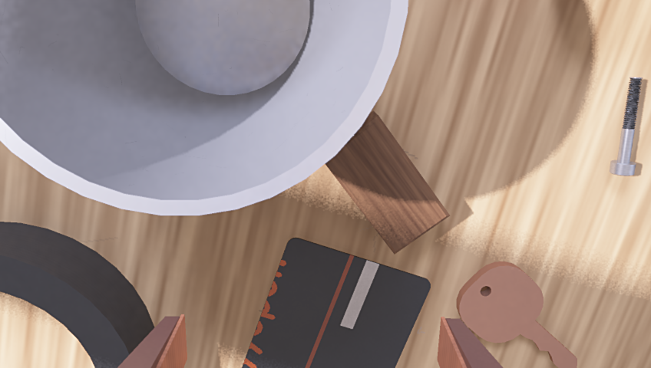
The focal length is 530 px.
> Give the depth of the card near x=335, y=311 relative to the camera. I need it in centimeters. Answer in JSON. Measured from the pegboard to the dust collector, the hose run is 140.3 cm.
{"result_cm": 18.9}
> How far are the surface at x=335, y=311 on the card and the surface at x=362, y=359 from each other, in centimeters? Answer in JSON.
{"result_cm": 2.3}
